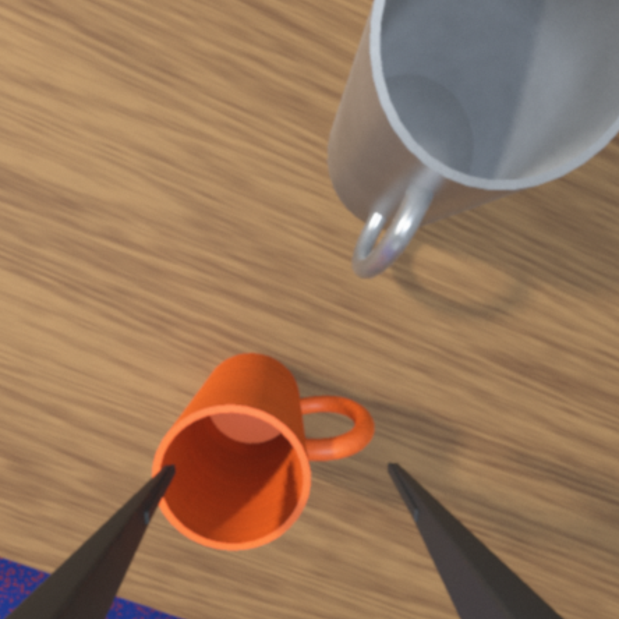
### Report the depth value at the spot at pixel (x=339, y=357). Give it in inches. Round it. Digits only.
9

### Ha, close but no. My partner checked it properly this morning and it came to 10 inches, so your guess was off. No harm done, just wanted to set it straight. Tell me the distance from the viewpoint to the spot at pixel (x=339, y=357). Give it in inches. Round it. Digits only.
10

